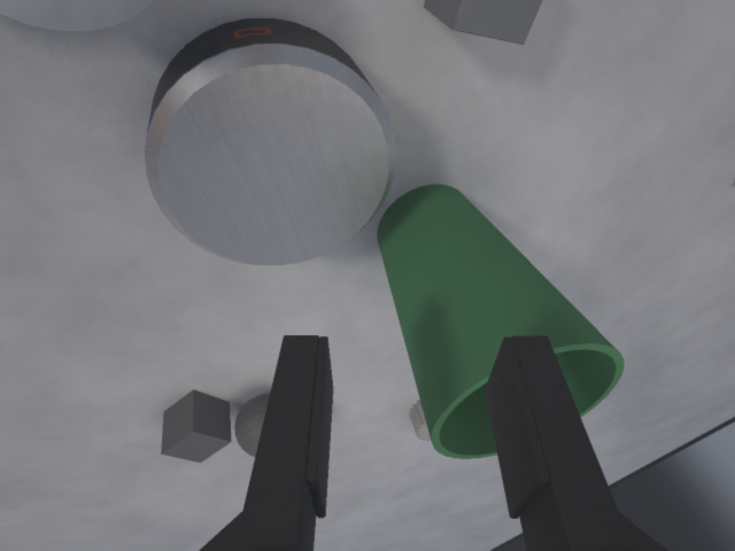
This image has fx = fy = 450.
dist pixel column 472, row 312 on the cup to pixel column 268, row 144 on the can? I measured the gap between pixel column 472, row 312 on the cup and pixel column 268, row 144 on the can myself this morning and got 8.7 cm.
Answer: 8.7 cm
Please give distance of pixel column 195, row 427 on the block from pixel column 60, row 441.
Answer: It comes to 9.3 cm.
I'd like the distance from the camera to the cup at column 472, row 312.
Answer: It's 15.2 cm away.
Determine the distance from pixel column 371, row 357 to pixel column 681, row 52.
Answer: It comes to 23.1 cm.
